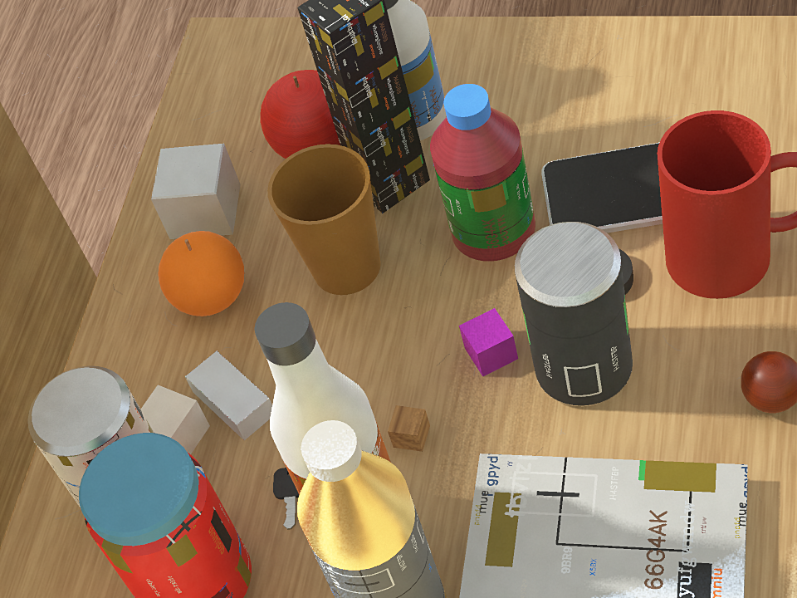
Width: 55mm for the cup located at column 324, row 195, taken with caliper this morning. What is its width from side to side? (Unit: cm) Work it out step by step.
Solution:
Physical size ≈ 5.5 cm (your figure)
There's nothing to calculate: the width is 5.5 cm.
